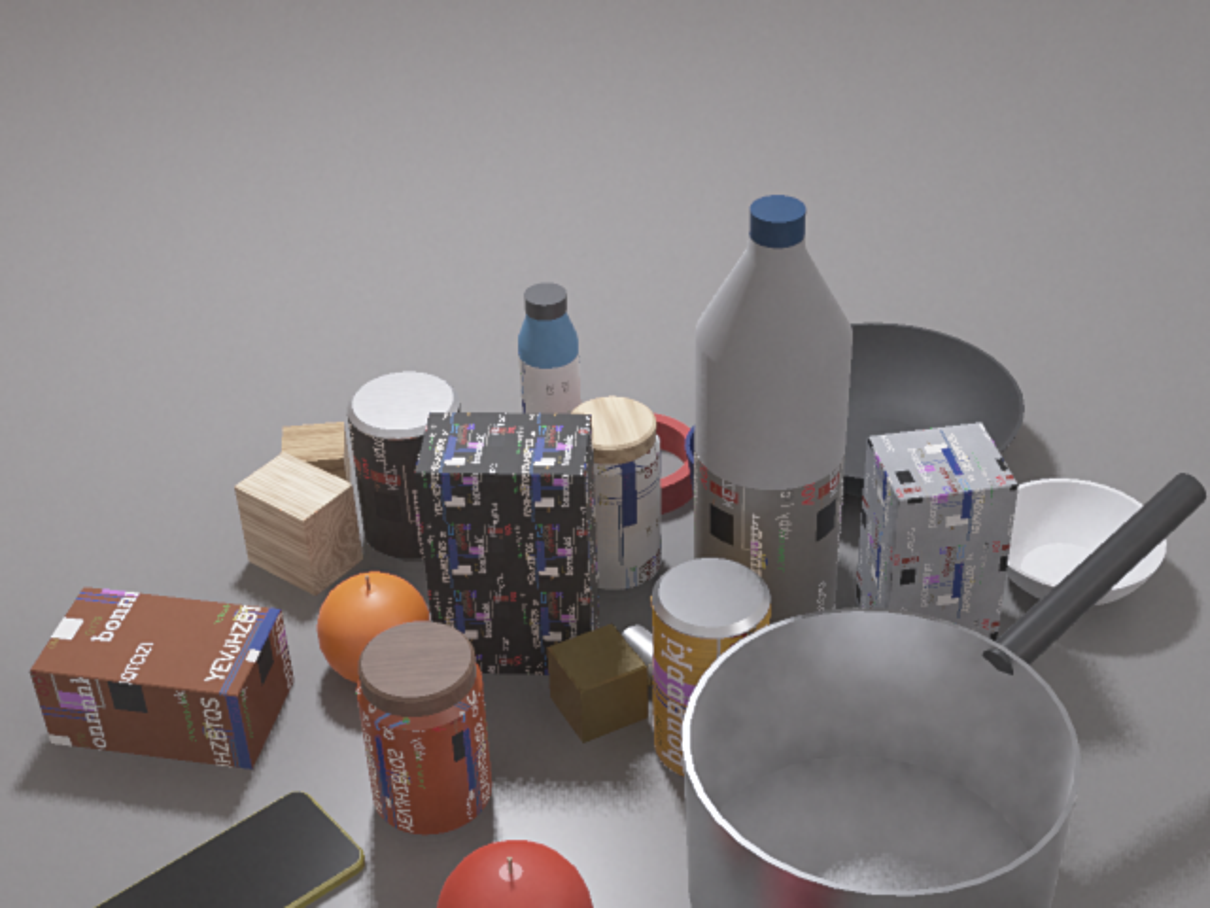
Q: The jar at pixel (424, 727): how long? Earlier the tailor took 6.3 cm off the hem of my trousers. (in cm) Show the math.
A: Distance ≈ 99.4 cm
Endpoints: (413, 624), (433, 833)
Size in pixels = √((433 − 413)² + (833 − 624)²) = 210 px
Focal length ≈ 1780 px
Physical size = distance × size in pixels ÷ focal length = 99.4 × 210 ÷ 1780 = 11.7 cm
